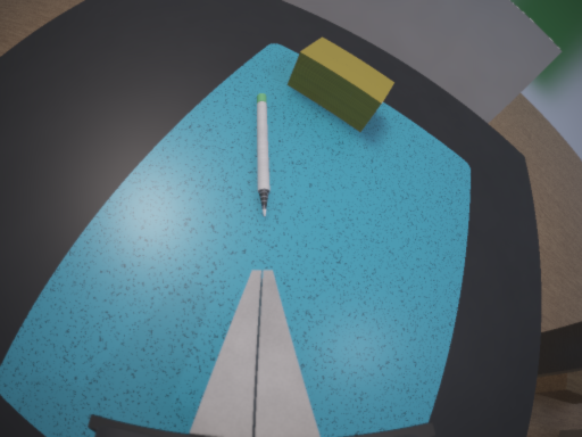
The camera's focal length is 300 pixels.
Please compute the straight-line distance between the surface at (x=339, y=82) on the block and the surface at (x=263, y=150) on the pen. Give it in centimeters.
10.3 centimeters
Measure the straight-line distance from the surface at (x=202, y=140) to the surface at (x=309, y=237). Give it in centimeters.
11.5 centimeters
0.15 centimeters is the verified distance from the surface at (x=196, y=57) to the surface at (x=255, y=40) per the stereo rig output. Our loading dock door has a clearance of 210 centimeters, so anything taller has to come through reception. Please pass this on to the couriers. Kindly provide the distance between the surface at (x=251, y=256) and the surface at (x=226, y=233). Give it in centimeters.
2.3 centimeters
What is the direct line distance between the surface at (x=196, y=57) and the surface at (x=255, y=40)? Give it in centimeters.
I think there's been a mix-up: it looks like 8.2 centimeters, not 0.15 centimeters.
